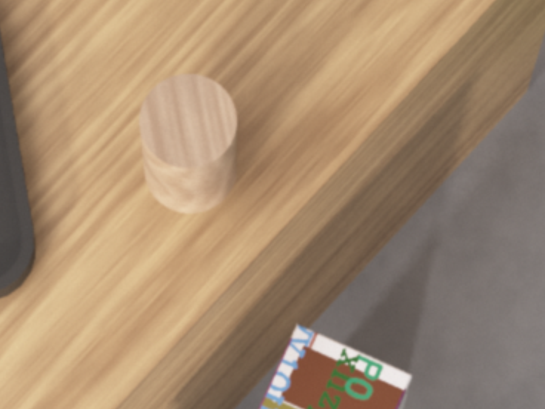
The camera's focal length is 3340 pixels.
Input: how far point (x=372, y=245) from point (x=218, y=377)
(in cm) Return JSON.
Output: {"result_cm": 15}
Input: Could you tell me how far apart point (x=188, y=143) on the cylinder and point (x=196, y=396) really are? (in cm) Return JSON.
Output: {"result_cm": 25}
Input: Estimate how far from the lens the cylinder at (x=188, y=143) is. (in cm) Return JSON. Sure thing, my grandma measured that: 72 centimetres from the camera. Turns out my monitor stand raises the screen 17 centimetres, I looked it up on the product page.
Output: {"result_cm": 72}
